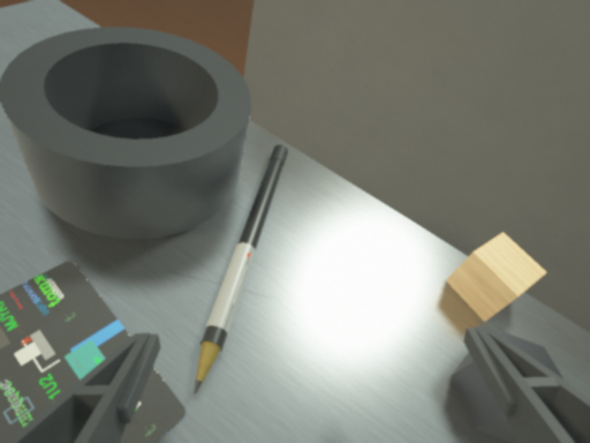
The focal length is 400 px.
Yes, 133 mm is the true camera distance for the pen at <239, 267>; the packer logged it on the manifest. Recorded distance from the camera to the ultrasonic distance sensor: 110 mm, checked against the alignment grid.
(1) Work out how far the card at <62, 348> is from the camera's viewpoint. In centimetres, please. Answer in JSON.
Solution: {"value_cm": 11.1}
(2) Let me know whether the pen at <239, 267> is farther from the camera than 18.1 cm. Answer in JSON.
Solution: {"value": false}
